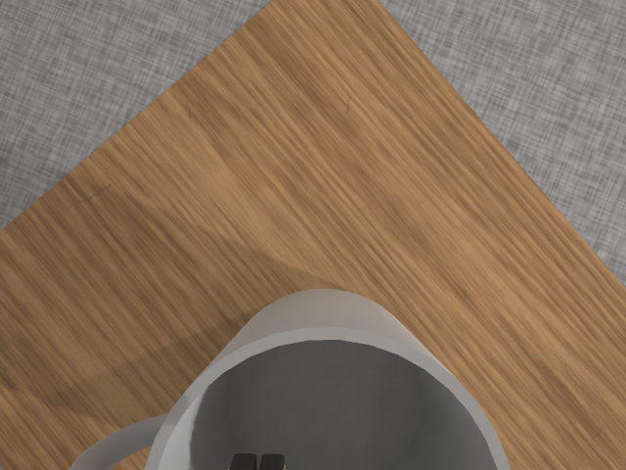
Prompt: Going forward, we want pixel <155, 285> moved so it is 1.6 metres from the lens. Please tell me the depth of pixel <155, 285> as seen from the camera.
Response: 0.204 metres

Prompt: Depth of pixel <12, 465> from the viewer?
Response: 0.204 metres

